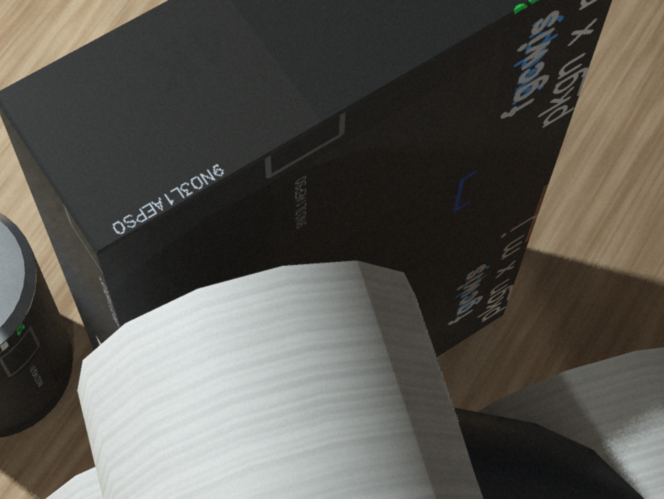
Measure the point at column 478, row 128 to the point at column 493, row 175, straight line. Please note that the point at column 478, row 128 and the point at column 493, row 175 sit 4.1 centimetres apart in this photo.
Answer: 4.1 centimetres
